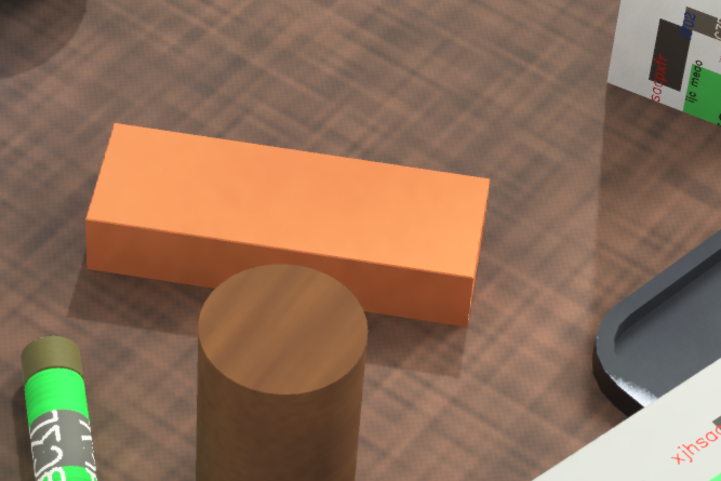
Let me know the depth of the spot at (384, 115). about 96.3cm
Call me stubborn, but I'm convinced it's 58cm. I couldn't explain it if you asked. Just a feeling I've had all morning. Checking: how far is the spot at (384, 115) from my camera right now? about 96.3cm
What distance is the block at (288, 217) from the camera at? about 89.6cm
